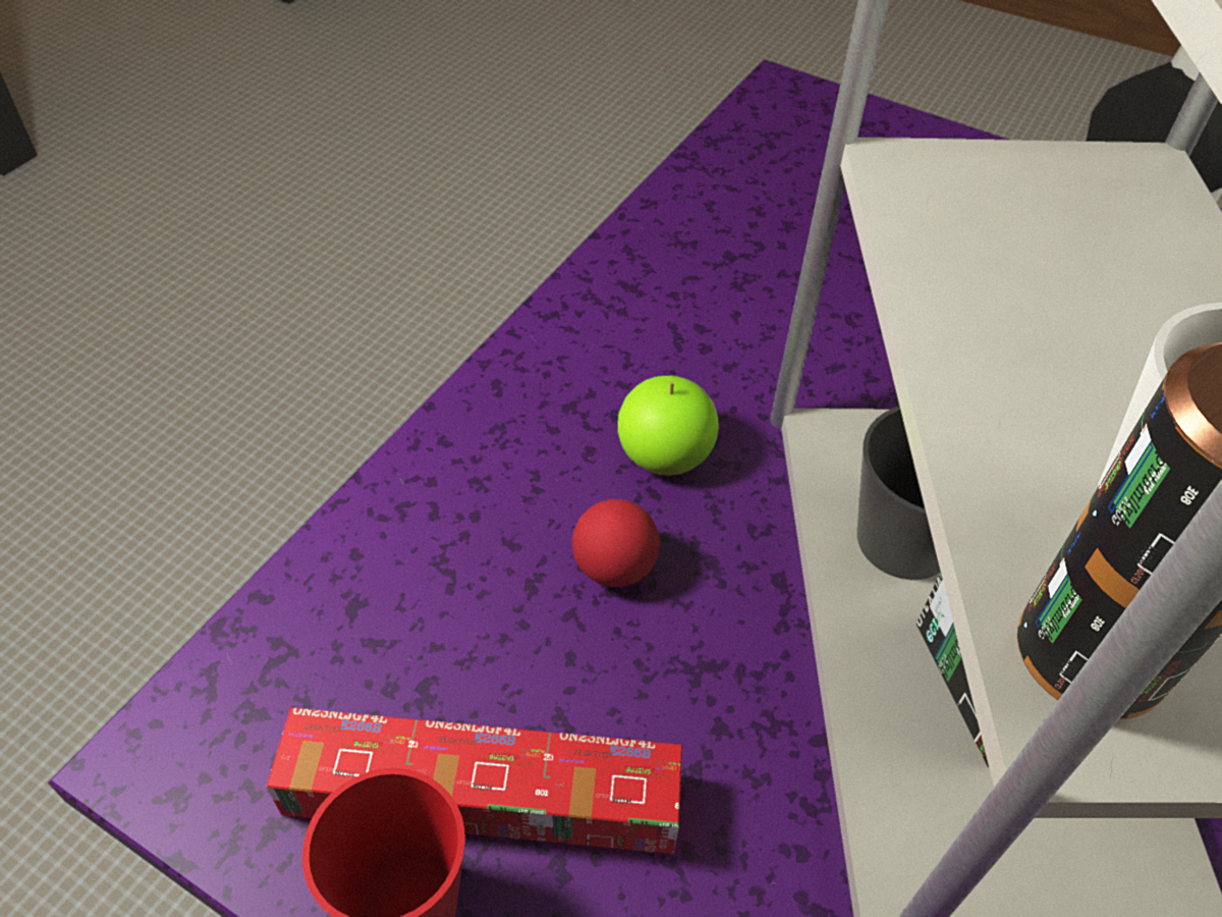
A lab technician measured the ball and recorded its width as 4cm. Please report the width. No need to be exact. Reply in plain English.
The physical width of the ball comes out to 4cm.
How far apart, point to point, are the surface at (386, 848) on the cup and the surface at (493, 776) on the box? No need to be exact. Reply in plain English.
Measured point to point, the surface at (386, 848) on the cup and the surface at (493, 776) on the box are 5cm apart.
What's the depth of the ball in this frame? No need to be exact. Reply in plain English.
Along the camera's viewing axis, the ball is 49cm out.
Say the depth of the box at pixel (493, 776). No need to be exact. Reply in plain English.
The camera depth at the box at pixel (493, 776) is 42cm.
